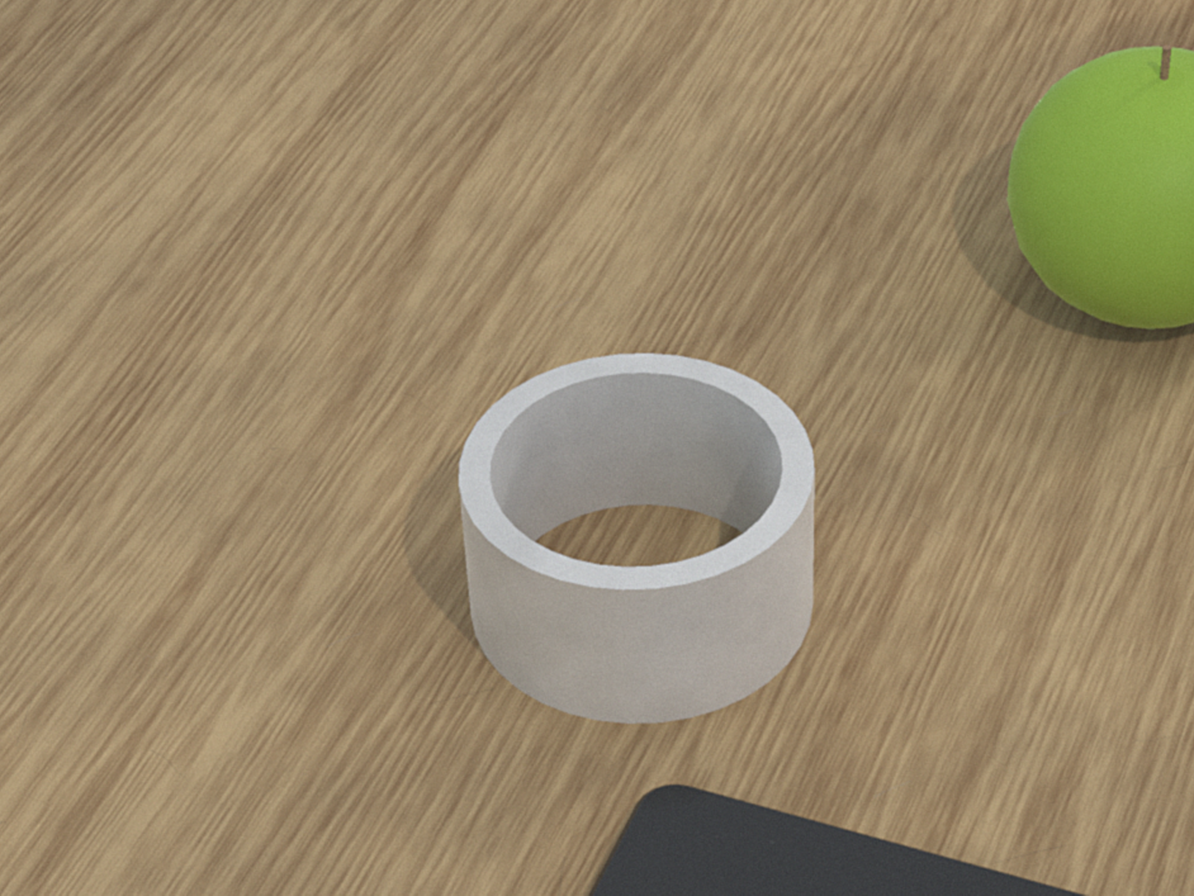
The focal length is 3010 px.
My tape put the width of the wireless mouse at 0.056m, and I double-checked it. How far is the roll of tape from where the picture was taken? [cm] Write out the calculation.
Real size ≈ 8.9 cm
Edges: (464, 538), (813, 538)
Size in pixels = 813 - 464 = 349 px
Distance = focal length × real size / size in pixels = 3010 × 8.9 / 349 = 76.8 cm
